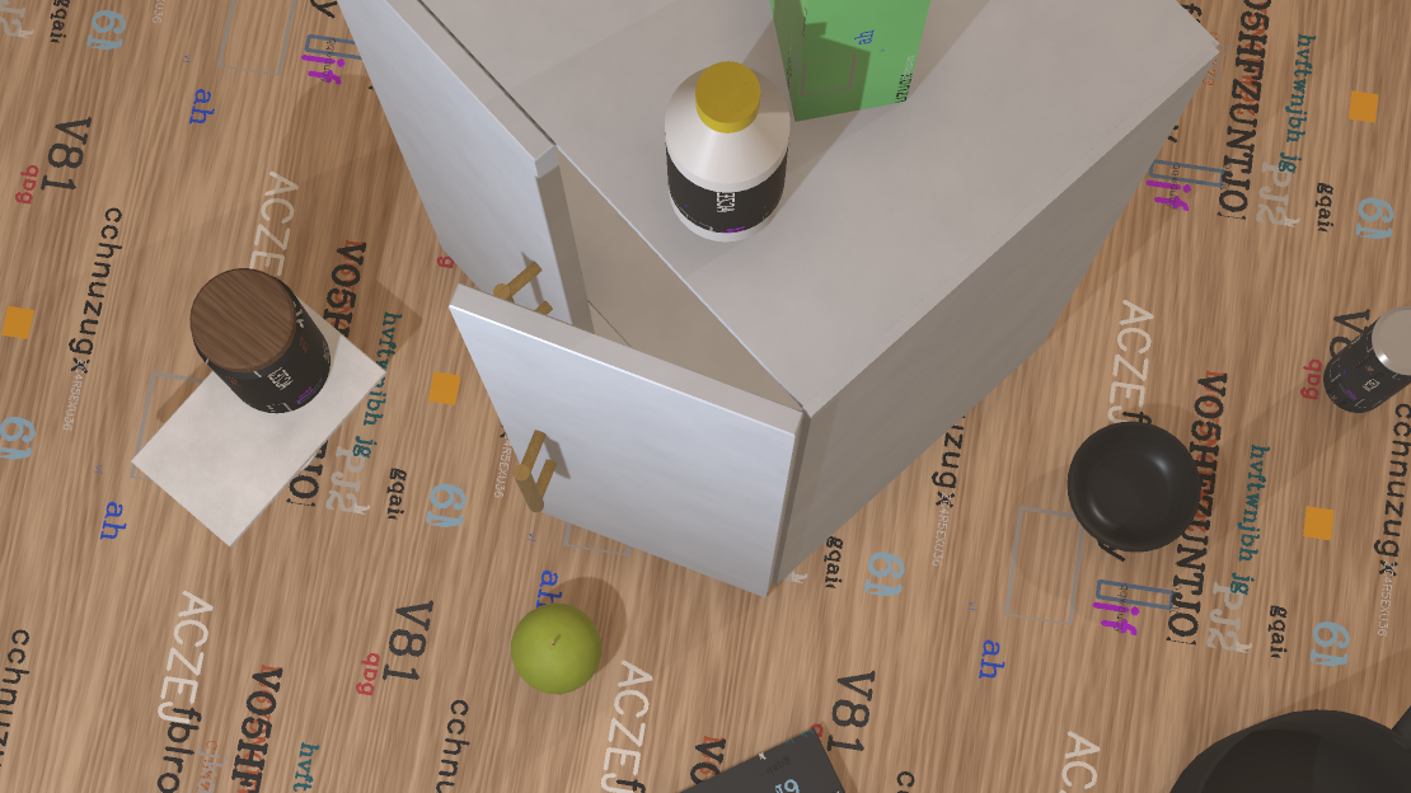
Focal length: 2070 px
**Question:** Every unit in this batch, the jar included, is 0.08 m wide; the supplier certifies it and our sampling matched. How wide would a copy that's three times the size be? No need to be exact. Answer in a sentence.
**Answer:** That comes to 0.24 m.

